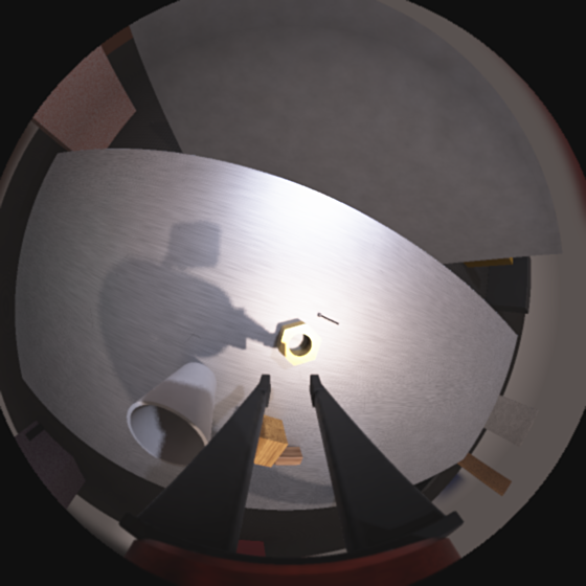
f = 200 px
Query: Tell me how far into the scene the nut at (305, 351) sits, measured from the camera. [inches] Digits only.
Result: 7.8
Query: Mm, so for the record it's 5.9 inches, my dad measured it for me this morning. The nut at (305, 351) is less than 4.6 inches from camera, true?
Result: no
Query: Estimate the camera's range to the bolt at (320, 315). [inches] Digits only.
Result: 6.1
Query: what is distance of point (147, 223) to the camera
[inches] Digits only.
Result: 5.1
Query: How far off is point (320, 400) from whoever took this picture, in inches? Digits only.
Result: 2.9
